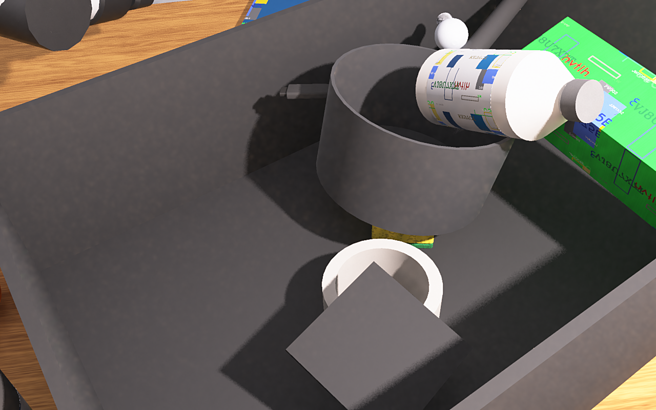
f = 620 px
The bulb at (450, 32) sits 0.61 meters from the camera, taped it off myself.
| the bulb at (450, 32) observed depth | 0.61 meters |
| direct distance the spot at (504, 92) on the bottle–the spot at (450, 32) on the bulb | 0.179 meters |
